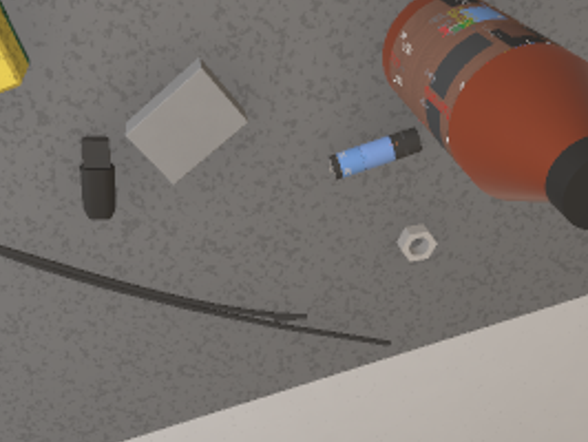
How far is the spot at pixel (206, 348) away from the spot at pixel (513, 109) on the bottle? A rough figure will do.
27 cm
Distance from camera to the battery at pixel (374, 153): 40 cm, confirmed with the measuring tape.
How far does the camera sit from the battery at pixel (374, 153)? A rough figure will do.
40 cm
